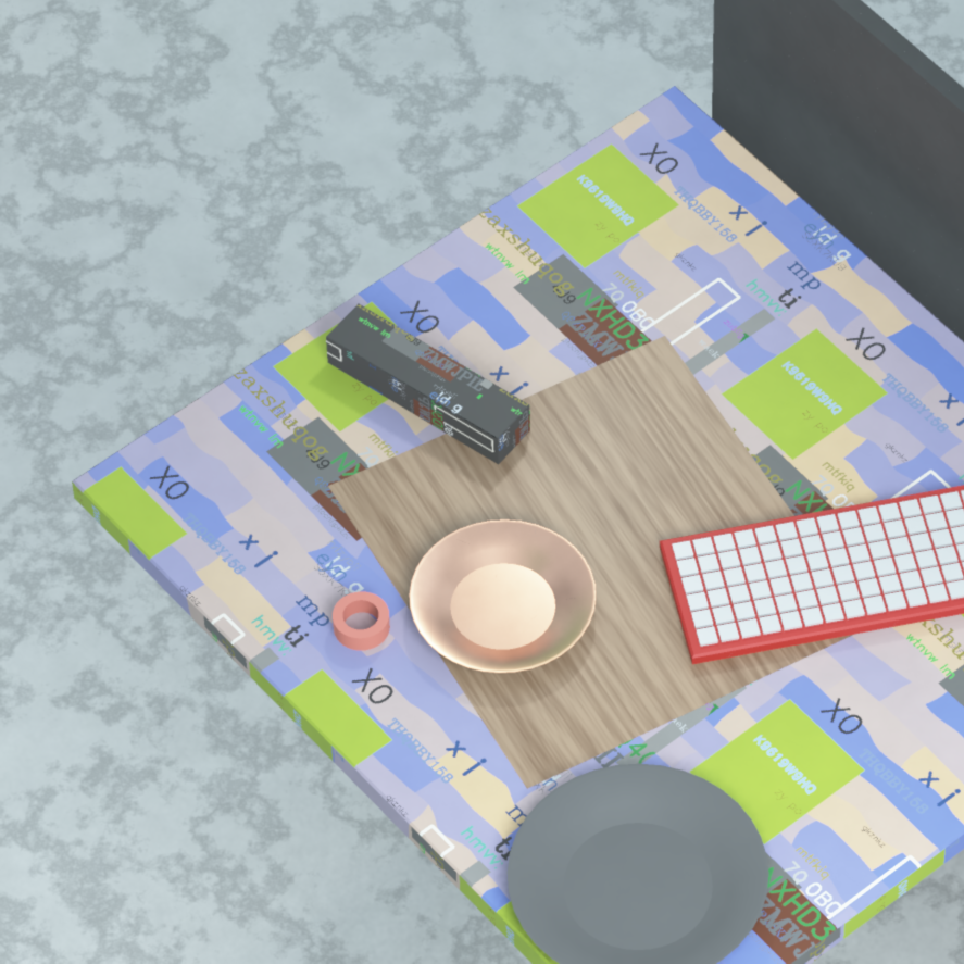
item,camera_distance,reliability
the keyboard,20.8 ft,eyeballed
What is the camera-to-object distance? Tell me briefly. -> Estimated at 15.5 ft.
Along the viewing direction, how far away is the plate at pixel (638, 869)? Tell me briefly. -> Close to 15 ft.
